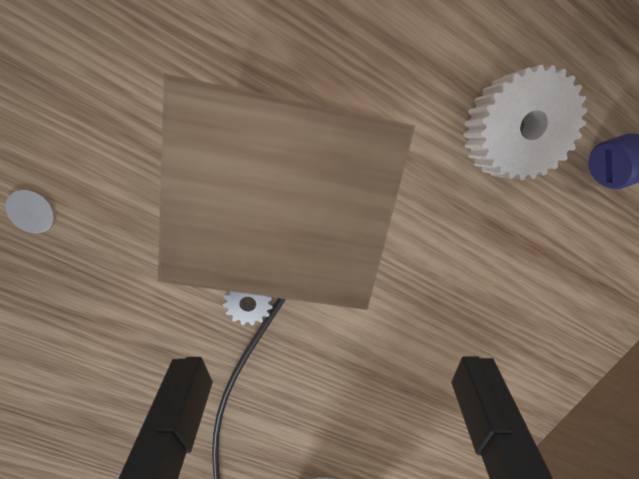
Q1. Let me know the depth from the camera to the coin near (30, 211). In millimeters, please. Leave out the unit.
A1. 138

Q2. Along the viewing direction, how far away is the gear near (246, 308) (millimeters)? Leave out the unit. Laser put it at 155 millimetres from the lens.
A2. 155

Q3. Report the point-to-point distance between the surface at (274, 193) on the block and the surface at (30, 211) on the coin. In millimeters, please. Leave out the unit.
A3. 136

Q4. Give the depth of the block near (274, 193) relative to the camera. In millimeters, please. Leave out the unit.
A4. 74

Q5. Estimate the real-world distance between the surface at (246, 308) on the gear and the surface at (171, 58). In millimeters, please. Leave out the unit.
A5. 117

